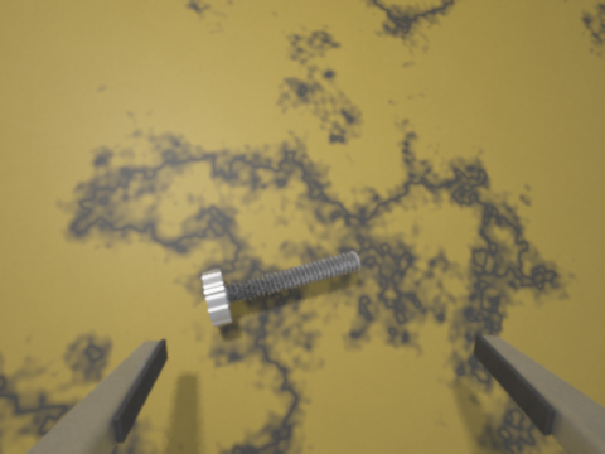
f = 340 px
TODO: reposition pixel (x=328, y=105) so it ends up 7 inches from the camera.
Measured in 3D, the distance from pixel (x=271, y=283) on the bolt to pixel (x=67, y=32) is 5 inches.
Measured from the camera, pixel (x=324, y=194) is 6 inches away.
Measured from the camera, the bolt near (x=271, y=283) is 5 inches away.
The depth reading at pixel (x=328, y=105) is 6 inches.
